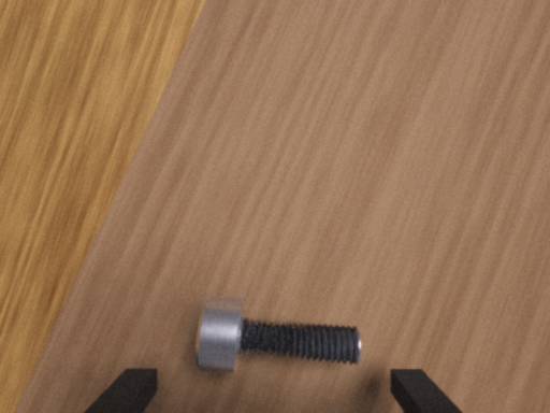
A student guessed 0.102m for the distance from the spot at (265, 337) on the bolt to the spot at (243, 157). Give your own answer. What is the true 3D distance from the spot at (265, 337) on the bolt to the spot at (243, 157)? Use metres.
0.083
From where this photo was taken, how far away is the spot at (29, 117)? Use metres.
0.178
